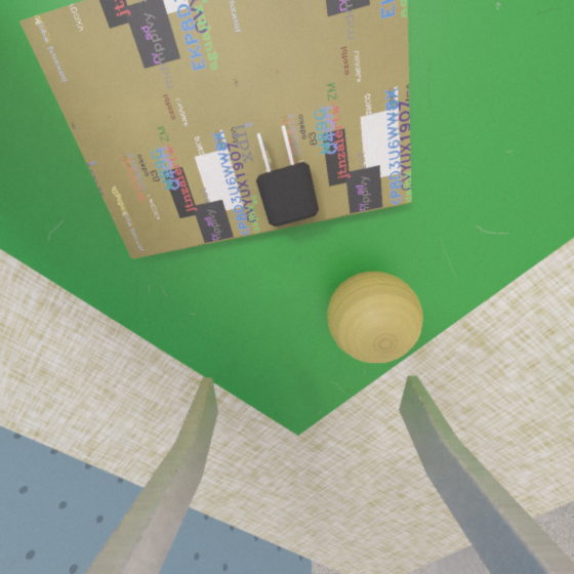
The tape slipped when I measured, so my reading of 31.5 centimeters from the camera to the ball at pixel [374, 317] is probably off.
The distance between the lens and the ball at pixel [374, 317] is 15.2 centimeters.
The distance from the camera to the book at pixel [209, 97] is 14.6 centimeters.
